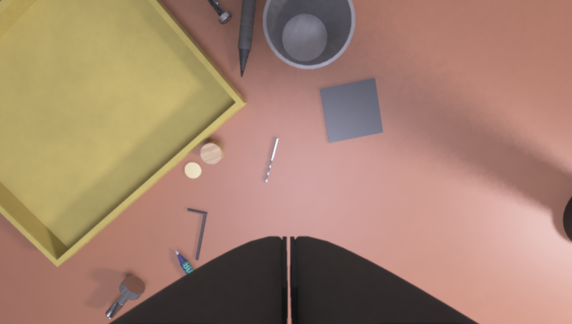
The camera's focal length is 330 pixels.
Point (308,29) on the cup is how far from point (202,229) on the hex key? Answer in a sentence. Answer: Going straight from point (202,229) on the hex key to point (308,29) on the cup covers 26.5 centimetres.
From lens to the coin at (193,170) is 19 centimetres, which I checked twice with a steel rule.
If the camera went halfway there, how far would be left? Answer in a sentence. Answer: That would be 9.5 centimetres.
